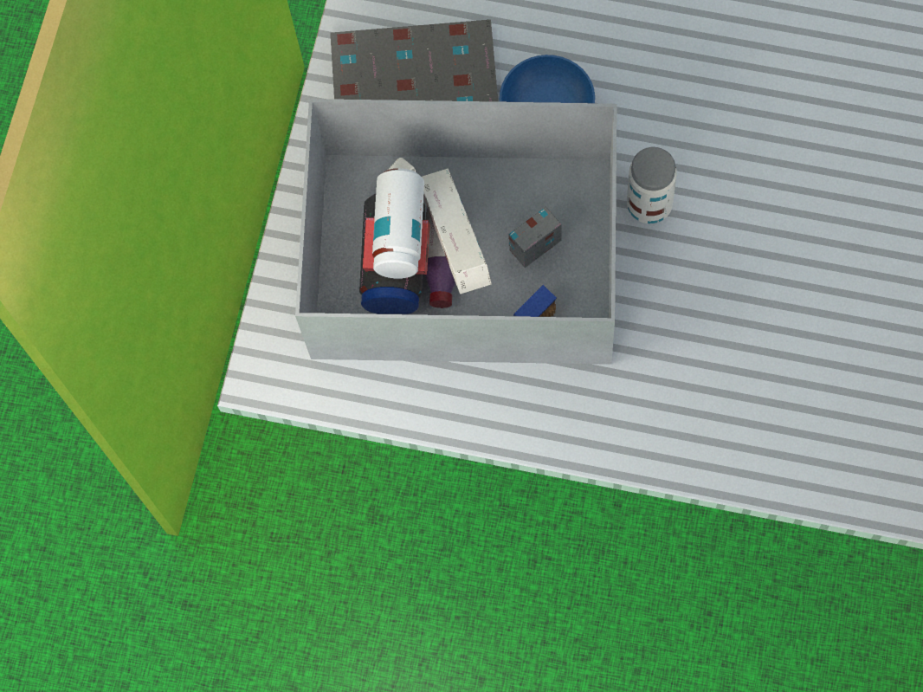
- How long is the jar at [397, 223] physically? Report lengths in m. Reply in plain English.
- Looks like 0.14 m.
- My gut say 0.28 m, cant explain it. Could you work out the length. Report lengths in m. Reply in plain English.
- About 0.14 m.
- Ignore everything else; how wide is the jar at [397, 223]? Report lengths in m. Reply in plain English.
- I'd put it at 0.06 m.
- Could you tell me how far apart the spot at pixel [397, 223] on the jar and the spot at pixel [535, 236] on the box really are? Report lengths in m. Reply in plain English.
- It's about 0.2 m.
